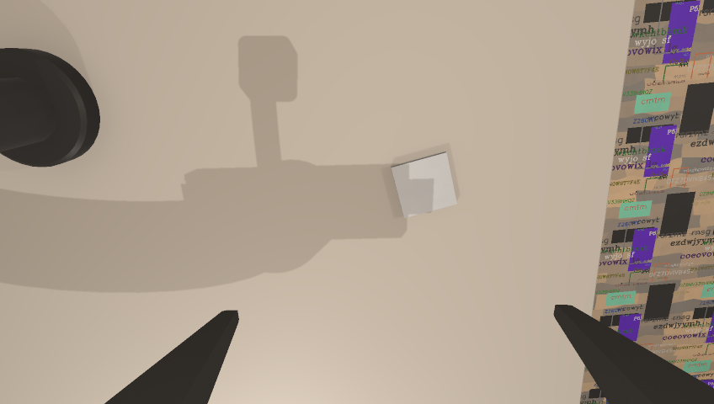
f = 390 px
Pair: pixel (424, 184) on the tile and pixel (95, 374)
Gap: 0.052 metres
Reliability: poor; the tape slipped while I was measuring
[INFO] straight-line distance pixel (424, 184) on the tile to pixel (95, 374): 0.392 metres
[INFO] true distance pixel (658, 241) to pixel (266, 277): 1.187 metres
